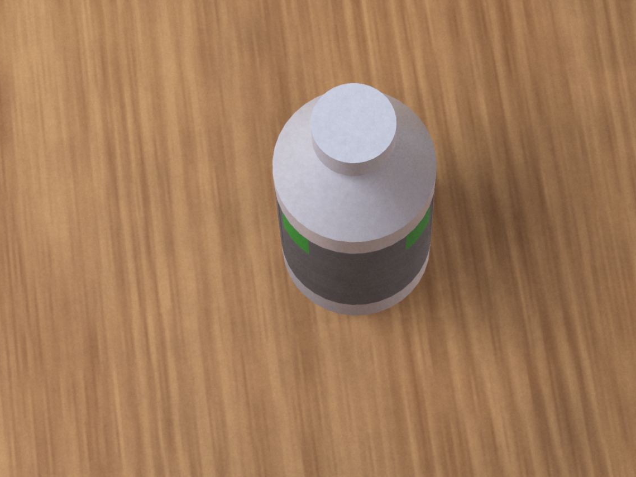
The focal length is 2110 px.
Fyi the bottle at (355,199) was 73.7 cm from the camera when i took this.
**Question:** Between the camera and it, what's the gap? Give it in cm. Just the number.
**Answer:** 73.7

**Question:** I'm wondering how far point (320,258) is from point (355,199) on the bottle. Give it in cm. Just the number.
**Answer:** 4.7

